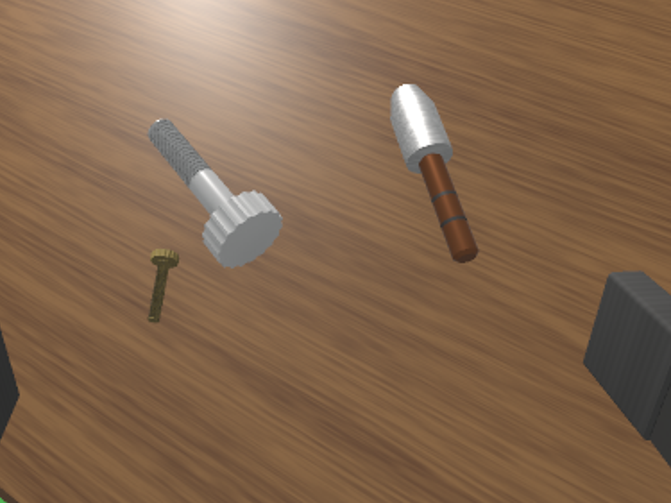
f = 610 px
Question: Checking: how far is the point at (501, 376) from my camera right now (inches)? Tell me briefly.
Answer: Somewhere near 5.5 inches.

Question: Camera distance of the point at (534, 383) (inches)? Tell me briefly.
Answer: Around 5.5 inches.

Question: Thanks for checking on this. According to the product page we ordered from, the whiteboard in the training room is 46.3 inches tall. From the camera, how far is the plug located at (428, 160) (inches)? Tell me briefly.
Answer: I'd estimate 6.2 inches.

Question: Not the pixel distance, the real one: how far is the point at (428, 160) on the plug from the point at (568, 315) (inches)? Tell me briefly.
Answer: About 1.9 inches.

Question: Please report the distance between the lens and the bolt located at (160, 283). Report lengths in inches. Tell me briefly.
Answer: 5.8 inches or so.

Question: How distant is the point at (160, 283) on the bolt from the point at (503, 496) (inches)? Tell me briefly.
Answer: My estimate is 3.6 inches.

